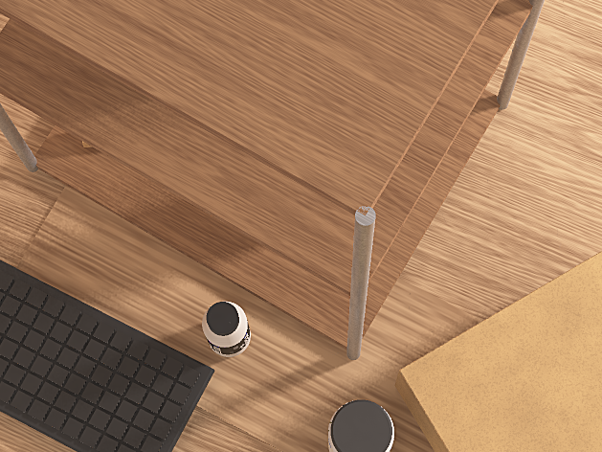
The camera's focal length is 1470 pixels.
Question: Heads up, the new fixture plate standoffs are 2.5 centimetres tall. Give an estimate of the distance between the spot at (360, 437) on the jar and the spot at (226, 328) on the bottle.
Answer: Straight line: 15.9 centimetres.

